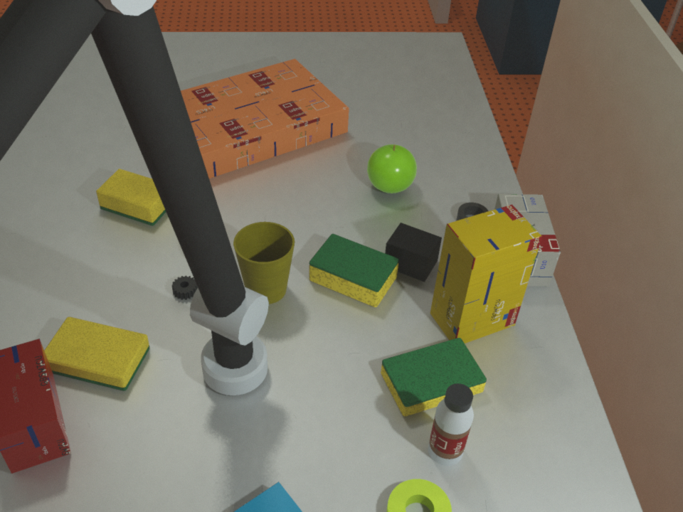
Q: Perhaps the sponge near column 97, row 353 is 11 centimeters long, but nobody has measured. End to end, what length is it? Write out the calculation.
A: Distance from the camera ≈ 96.4 cm
Edge pixels: (50, 342), (140, 364)
Apparent span = sqrt((140 - 50)^2 + (364 - 342)^2) = 93 px
Focal length ≈ 760 px
Physical span = distance from the camera * apparent span / focal length = 96.4 * 93 / 760 = 11.8 cm
